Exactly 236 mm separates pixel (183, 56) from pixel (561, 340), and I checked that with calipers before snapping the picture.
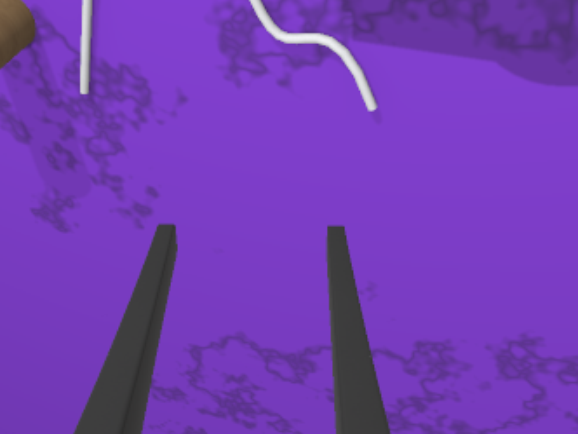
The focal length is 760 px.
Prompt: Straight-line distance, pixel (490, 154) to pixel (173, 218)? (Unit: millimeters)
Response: 180 mm.

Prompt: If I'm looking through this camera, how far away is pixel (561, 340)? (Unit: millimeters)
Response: 391 mm.

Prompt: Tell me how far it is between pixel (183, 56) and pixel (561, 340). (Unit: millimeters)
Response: 236 mm.

